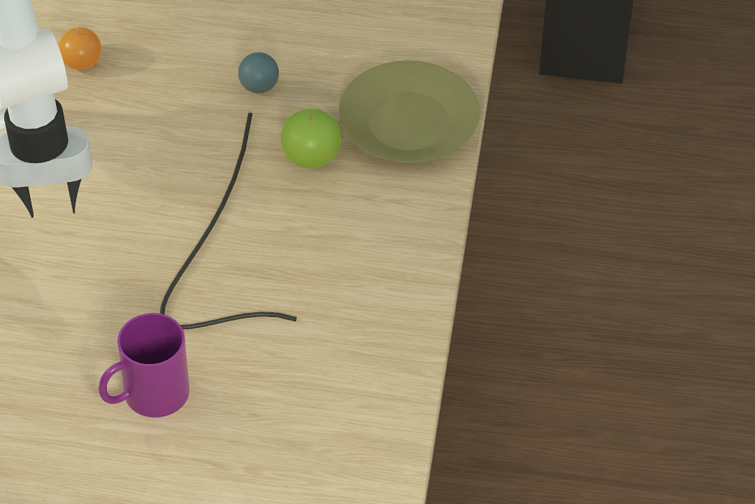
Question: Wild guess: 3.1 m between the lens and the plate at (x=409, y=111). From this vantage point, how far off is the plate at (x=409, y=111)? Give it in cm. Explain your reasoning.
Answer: Actual span ≈ 19.1 cm
Edge pixels: (338, 111), (479, 111)
Span in the image = 479 - 338 = 141 px
Focal length ≈ 2210 px
Depth = focal length × actual span / span in the image = 2210 × 19.1 / 141 = 299.4 cm
